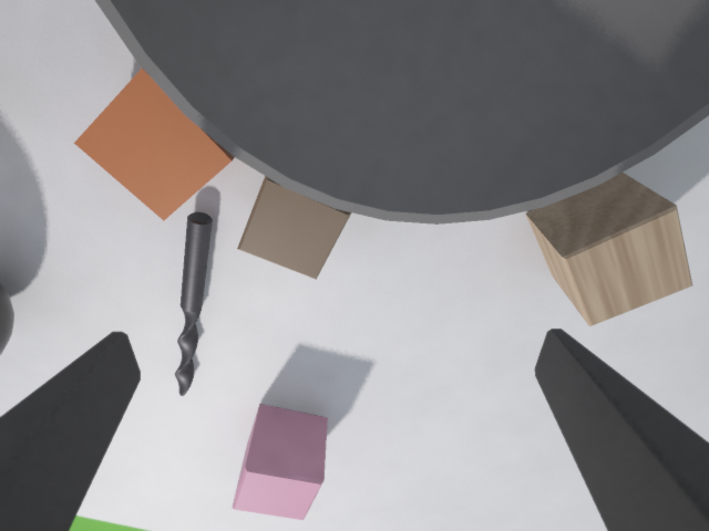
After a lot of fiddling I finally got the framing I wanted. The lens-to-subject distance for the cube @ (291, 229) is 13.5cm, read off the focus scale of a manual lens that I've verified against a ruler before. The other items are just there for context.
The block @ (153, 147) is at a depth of 11.8cm.
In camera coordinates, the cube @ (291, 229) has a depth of 13.5cm.
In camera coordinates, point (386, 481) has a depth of 26.9cm.
